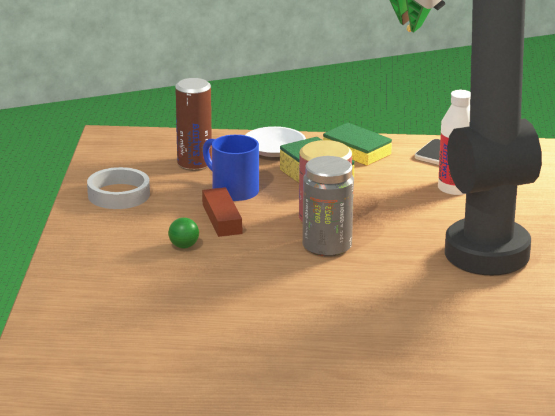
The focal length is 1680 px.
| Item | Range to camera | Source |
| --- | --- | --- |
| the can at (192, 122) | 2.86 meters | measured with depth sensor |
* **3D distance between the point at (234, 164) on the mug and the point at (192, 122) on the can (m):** 0.14
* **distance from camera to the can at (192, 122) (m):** 2.86
